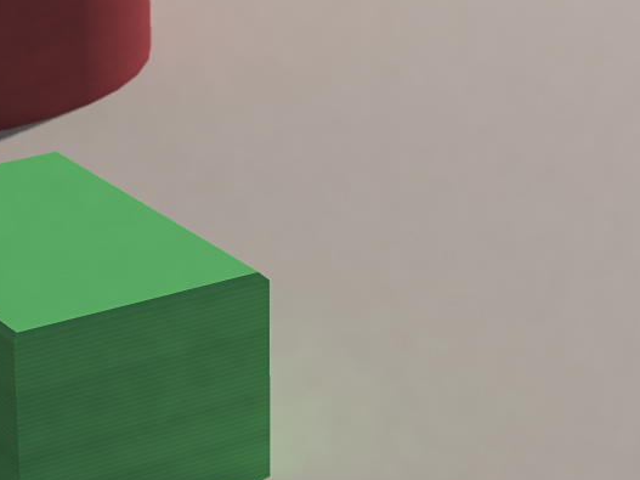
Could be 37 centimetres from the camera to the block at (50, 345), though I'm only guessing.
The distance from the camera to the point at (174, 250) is 28.7 centimetres.
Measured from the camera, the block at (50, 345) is 26.9 centimetres away.
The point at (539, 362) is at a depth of 31.9 centimetres.
